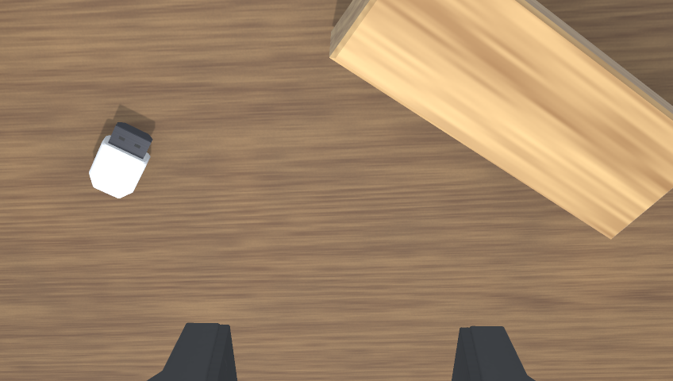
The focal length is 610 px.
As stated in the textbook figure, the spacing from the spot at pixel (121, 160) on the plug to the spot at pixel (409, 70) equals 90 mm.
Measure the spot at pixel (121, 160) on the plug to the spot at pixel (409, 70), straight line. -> 90 mm
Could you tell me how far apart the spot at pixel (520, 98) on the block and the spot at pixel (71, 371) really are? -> 201 mm
